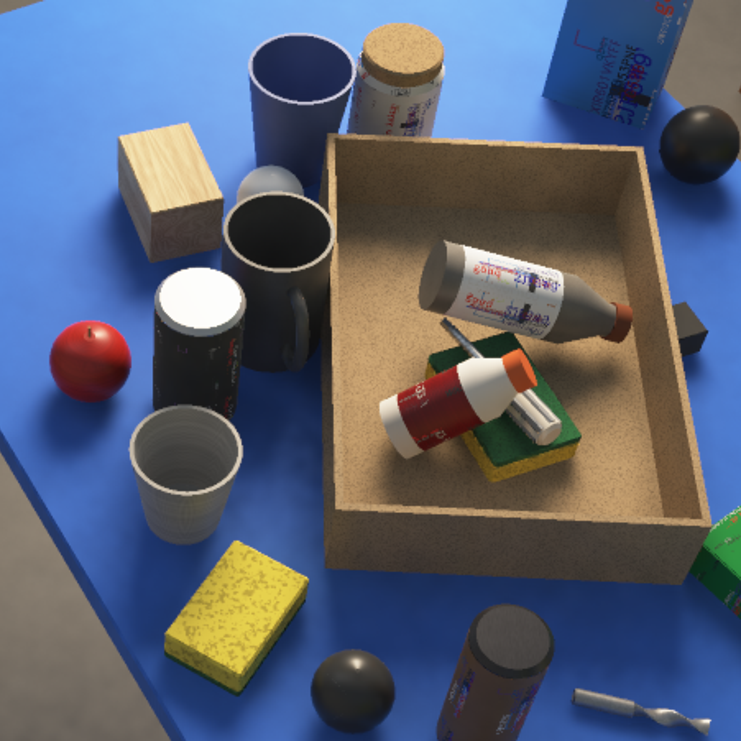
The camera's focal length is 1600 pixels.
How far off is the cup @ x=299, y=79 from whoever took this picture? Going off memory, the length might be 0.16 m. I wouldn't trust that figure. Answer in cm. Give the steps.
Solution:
True size ≈ 11.3 cm
Edge pixels: (272, 164), (313, 34)
Size in the image = √((313 - 272)² + (164 - 34)²) = 136 px
Distance from the camera = focal length · true size / size in the image = 1600 · 11.3 / 136 = 132.9 cm
